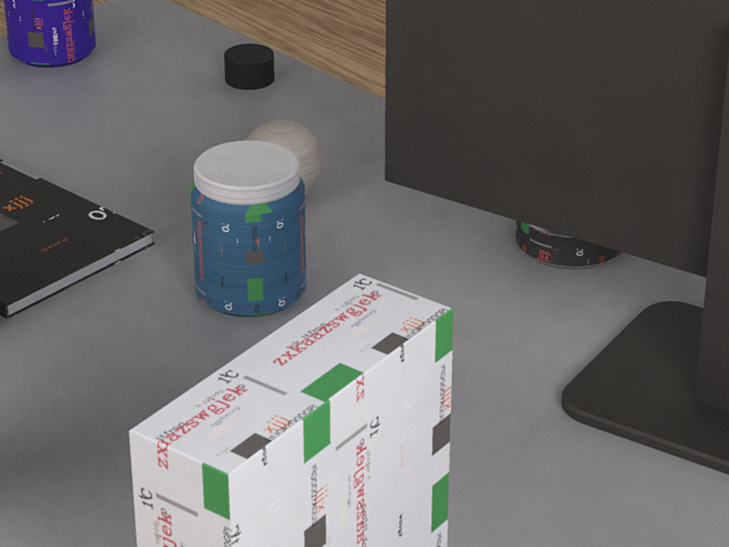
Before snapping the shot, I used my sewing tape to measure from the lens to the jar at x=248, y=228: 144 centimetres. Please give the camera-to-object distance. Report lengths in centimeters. 144 centimetres
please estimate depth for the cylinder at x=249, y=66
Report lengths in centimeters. 180.6 centimetres
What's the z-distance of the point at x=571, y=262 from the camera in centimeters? 153.7 centimetres
